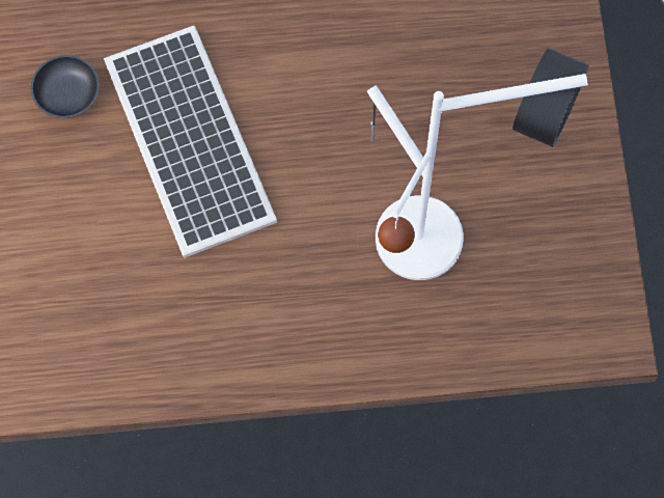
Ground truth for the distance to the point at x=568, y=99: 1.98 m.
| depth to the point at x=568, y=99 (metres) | 1.98 |
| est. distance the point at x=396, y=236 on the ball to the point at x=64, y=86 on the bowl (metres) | 0.61 |
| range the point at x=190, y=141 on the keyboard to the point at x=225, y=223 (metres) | 0.12 |
